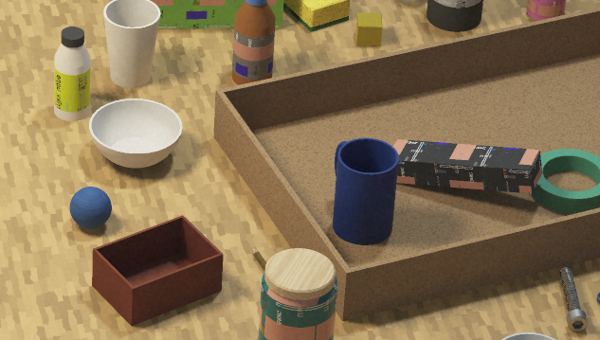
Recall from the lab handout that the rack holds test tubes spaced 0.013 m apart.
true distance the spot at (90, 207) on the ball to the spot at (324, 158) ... 0.34 m
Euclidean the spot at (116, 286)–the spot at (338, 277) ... 0.27 m
